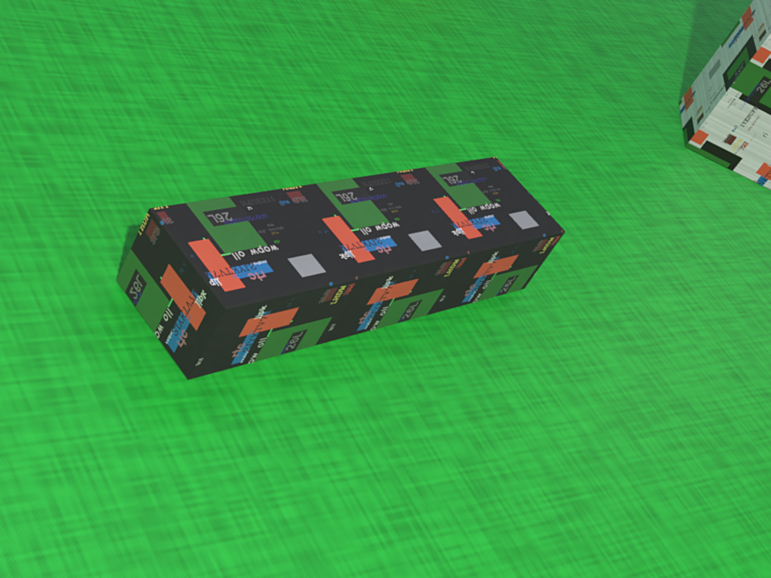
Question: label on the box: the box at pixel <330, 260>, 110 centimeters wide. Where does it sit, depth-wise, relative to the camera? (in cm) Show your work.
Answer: 110 centimeters can't be right, so I'll go by the picture.
Real size ≈ 5.9 cm
Edges: (320, 183), (361, 331)
Apparent size = √((361 − 320)² + (331 − 183)²) = 154 px
Focal length ≈ 1310 px
Distance from the camera = focal length × real size / apparent size = 1310 × 5.9 / 154 = 50.2 cm
